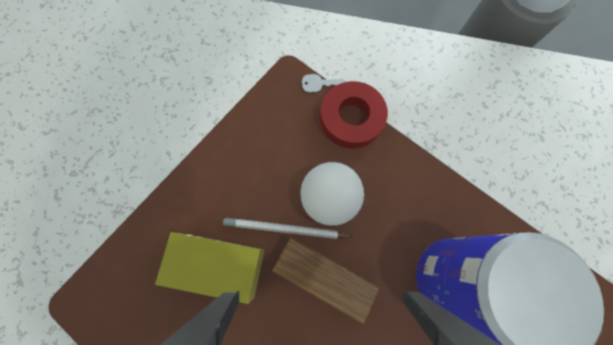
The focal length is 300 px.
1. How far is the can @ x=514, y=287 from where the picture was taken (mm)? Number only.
175
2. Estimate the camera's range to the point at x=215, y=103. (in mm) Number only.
324
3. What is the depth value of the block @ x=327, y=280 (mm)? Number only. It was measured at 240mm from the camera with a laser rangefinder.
240
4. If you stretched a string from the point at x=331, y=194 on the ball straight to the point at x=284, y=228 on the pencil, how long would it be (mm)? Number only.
65
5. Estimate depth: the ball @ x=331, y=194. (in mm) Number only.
229
